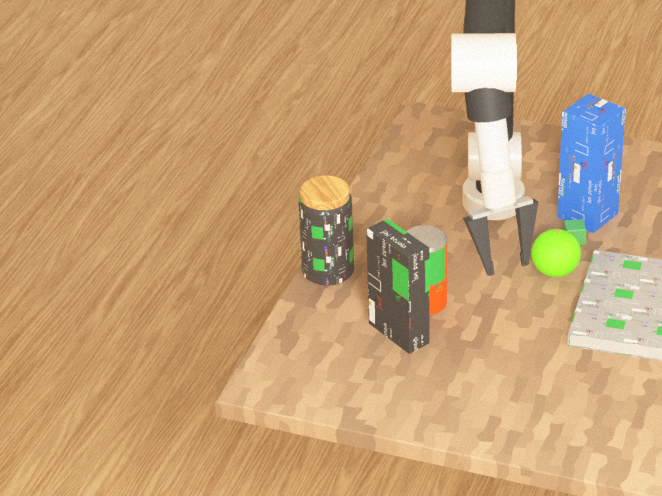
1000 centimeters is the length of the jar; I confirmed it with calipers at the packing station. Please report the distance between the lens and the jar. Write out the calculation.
1000 centimeters can't be right, so I'll go by the picture.
Actual size ≈ 16.3 cm
Edge pixels: (324, 176), (327, 284)
Apparent size = √((327 - 324)² + (284 - 176)²) = 108 px
Focal length ≈ 1890 px
Depth = focal length × actual size / apparent size = 1890 × 16.3 / 108 = 285.2 cm
